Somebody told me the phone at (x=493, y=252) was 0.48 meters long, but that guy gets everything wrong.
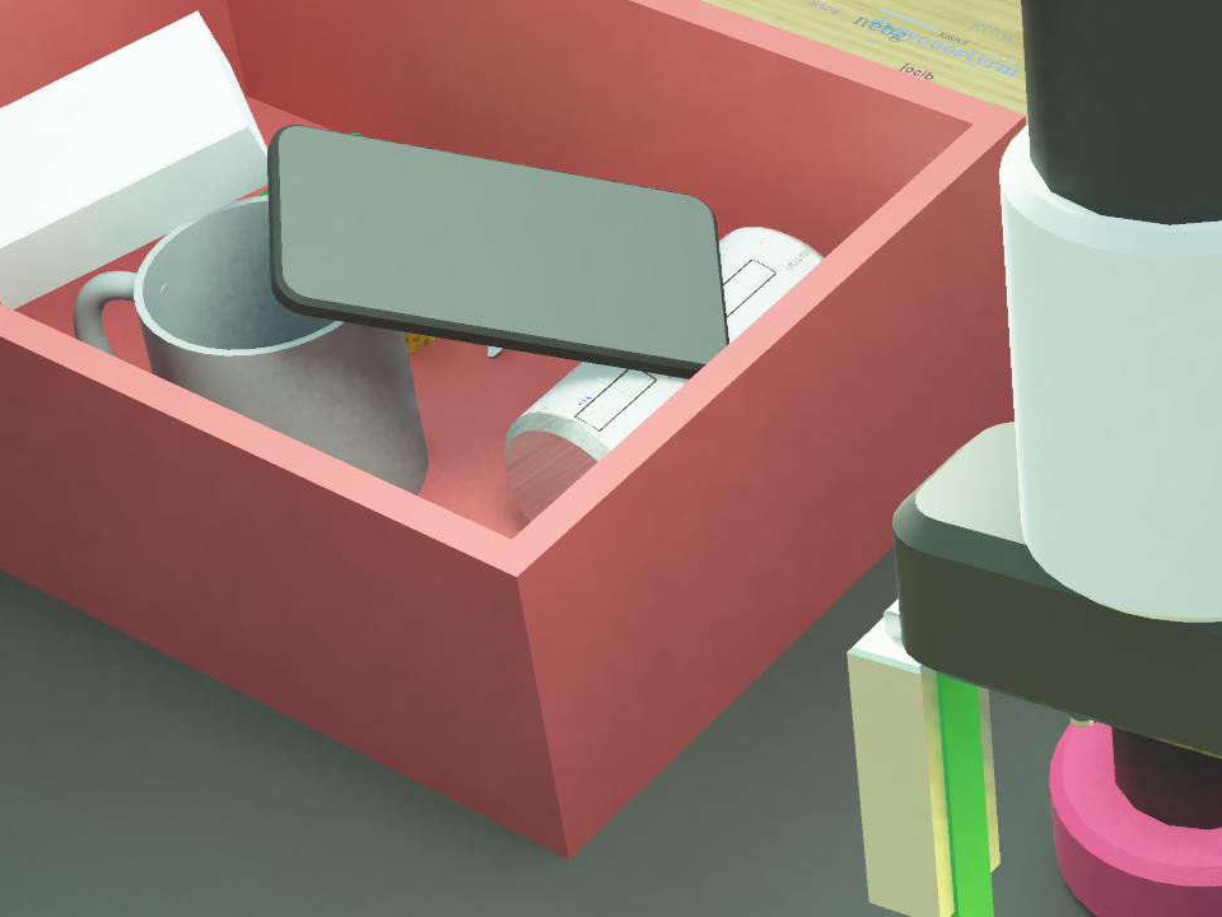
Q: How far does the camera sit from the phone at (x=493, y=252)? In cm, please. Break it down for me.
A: Physical size ≈ 15.7 cm
Opposite edges: (268, 214), (723, 290)
Size in pixels = √((723 - 268)² + (290 - 214)²) = 461 px
Focal length ≈ 4370 px
Depth = focal length · physical size / size in pixels = 4370 · 15.7 / 461 = 148.8 cm
